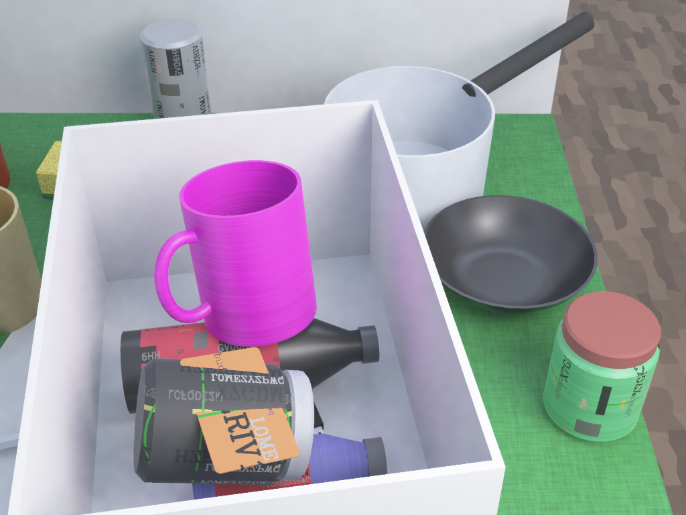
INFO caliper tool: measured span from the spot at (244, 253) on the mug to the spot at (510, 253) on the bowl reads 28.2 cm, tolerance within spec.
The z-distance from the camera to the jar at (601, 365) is 56 cm.
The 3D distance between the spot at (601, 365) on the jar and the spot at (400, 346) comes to 14.7 cm.
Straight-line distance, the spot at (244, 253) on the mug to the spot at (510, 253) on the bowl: 28.2 cm.
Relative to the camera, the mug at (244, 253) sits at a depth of 54.8 cm.
